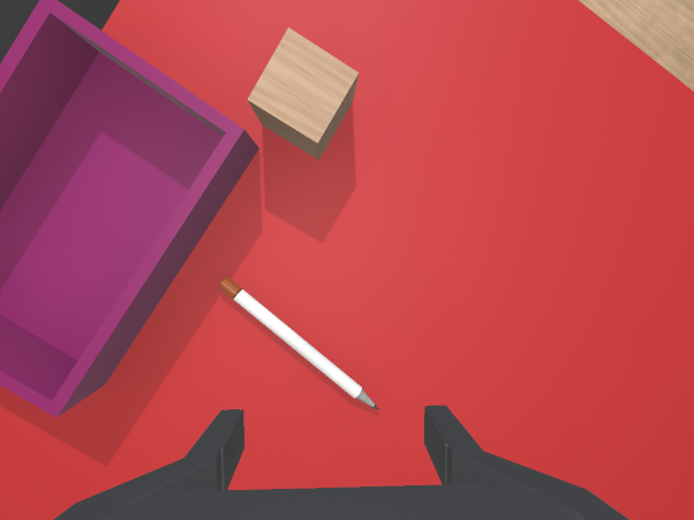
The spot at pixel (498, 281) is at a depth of 8 inches.
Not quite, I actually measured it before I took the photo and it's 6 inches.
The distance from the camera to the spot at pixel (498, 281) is 6 inches.
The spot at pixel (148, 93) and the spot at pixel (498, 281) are 6 inches apart.
